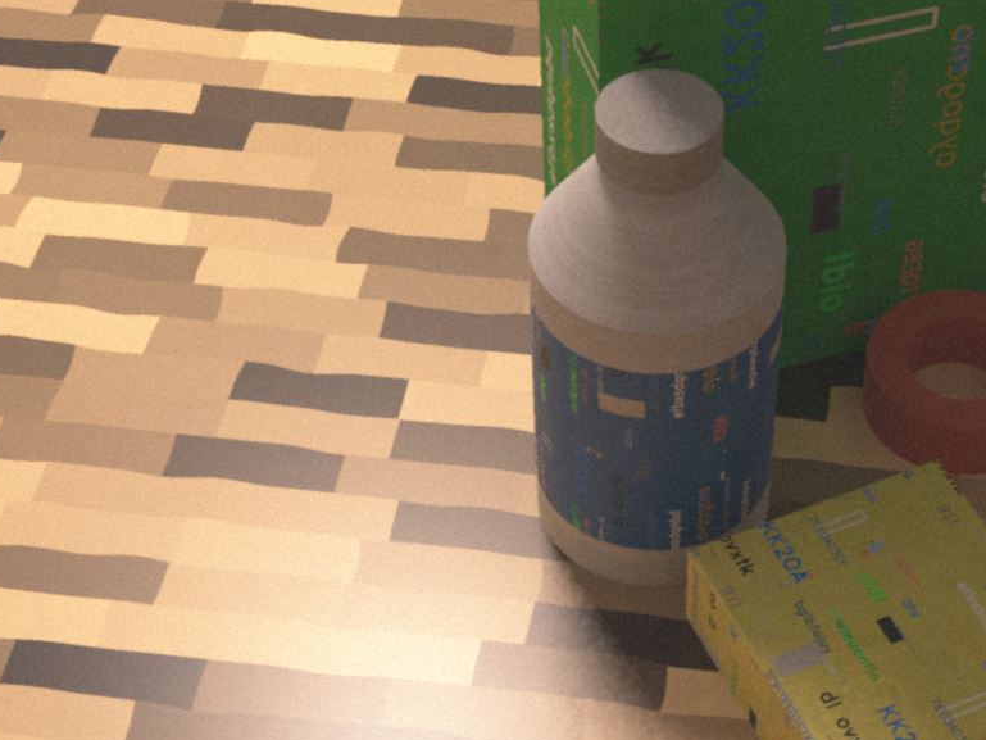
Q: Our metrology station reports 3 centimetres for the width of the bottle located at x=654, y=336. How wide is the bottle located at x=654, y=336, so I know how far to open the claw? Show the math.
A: Physical span ≈ 3.0 cm (from the question)
There's nothing to calculate: the width is 3.0 cm.
